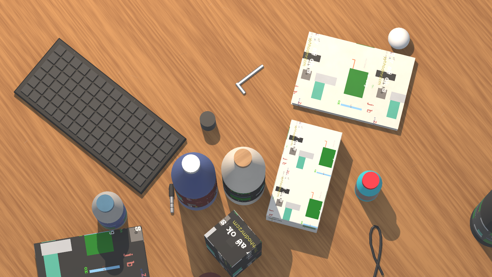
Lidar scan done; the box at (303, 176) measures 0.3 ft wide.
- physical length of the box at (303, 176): 0.6 ft
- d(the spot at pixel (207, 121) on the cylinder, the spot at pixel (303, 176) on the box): 0.6 ft
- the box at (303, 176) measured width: 0.3 ft
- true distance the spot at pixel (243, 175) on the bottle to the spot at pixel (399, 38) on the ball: 1.4 ft
